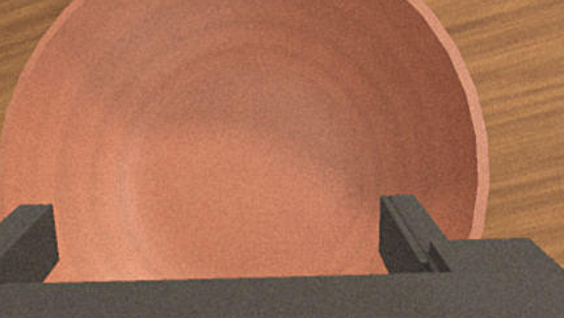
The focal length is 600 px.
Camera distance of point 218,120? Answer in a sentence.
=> Point 218,120 sits 221 millimetres from the camera.
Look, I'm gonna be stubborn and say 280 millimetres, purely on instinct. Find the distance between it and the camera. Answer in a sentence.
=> Point 218,120 has a depth from the camera of 221 millimetres.
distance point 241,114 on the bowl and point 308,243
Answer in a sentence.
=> Point 241,114 on the bowl and point 308,243 are 52 millimetres apart.
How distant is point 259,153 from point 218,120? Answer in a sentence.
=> The straight-line distance between point 218,120 and point 259,153 is 20 millimetres.
